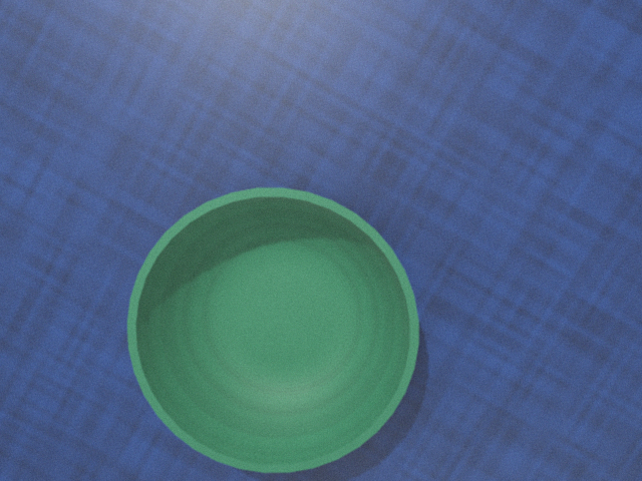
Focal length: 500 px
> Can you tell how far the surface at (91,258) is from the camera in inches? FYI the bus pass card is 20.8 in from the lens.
Roughly 8.2 in.
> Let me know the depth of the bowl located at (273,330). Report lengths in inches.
Roughly 8 in.
